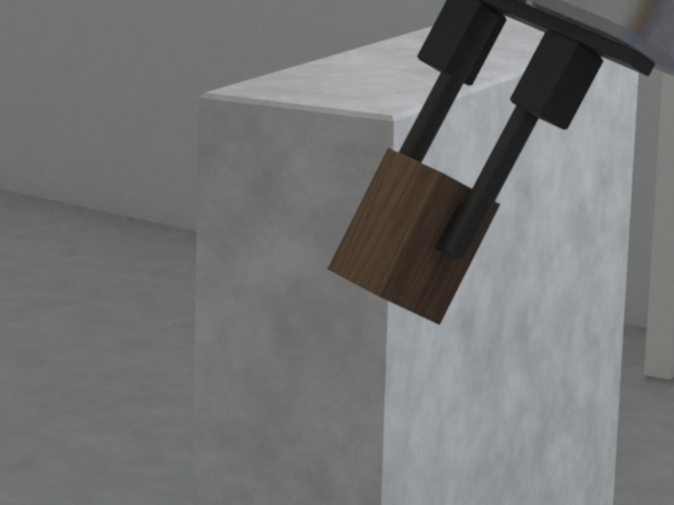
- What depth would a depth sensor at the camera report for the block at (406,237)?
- 38.3 inches
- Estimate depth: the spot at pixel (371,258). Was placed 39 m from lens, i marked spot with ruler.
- About 38.6 inches, going by the photo. Is 39 m a typo?
